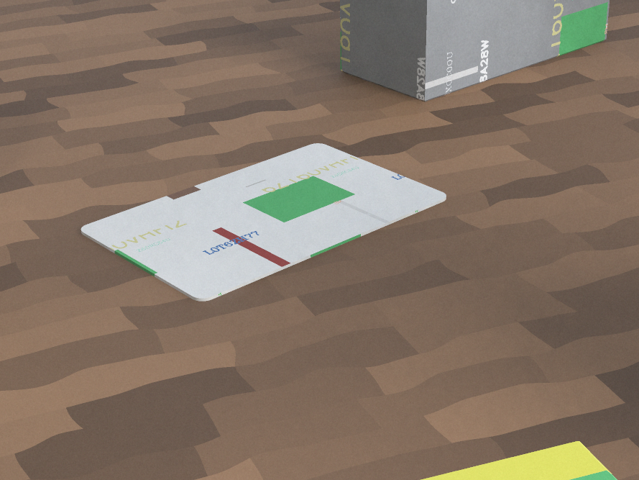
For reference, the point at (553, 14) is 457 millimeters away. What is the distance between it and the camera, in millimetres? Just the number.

457

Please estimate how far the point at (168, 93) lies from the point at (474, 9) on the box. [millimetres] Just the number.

104

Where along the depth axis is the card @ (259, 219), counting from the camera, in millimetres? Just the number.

351

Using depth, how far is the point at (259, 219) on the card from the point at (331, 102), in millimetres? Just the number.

91

